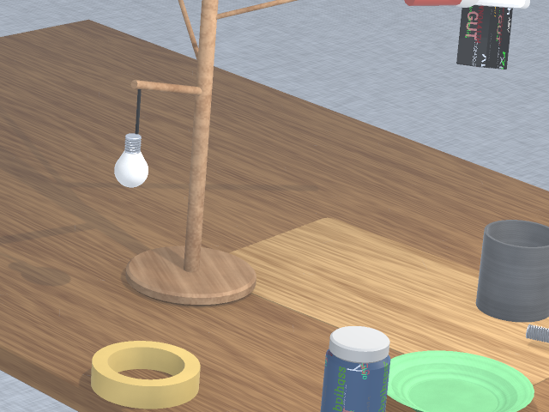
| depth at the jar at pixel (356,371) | 7ft |
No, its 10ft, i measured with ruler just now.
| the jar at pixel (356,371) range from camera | 10ft |
